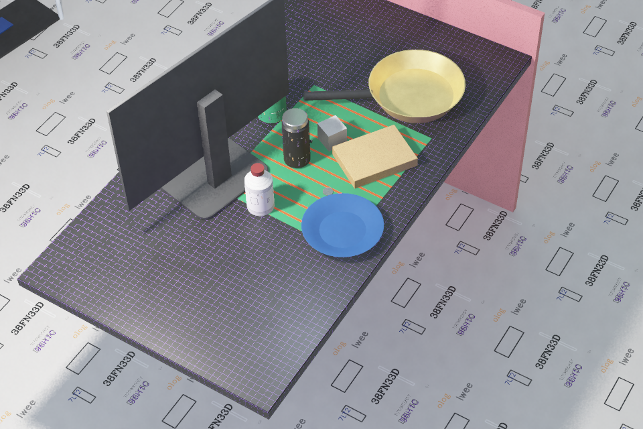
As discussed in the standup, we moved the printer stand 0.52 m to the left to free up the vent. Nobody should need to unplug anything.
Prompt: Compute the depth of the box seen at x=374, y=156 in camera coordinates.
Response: Around 3.06 m.

